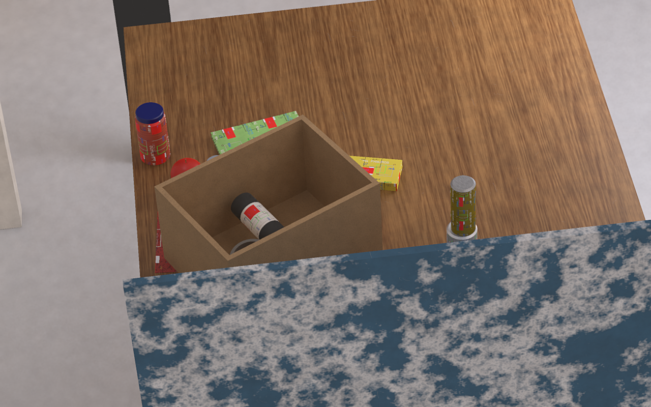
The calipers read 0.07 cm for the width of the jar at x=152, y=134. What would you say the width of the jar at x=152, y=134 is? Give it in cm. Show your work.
0.07 cm can't be right, so I'll go by the picture.
Distance ≈ 496.7 cm
Edges: (137, 135), (167, 131)
Size in pixels = √((167 - 137)² + (135 - 131)²) = 30 px
Focal length ≈ 2090 px
True size = distance · size in pixels / focal length = 496.7 · 30 / 2090 = 7.1 cm
